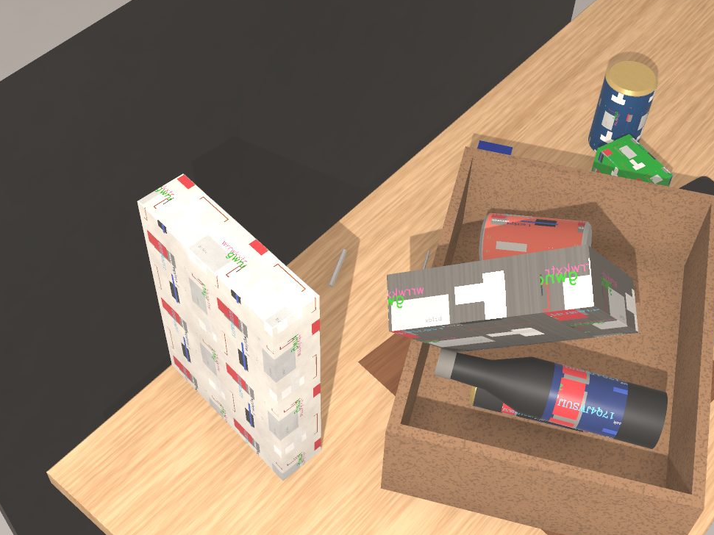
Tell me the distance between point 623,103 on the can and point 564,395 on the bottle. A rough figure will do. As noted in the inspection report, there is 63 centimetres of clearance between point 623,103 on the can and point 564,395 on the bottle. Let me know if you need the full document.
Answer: 63 centimetres
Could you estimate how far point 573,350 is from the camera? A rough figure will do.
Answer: ~168 centimetres
